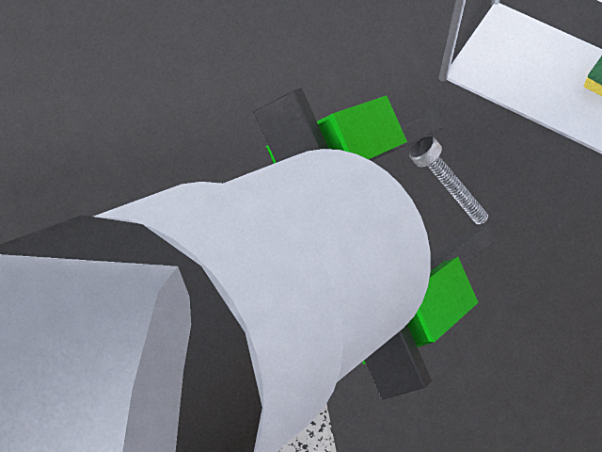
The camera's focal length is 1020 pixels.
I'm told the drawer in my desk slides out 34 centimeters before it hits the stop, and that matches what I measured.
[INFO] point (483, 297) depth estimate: 138 centimeters.
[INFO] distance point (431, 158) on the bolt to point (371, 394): 96 centimeters.
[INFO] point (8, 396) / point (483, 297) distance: 129 centimeters.
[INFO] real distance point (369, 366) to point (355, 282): 7 centimeters.
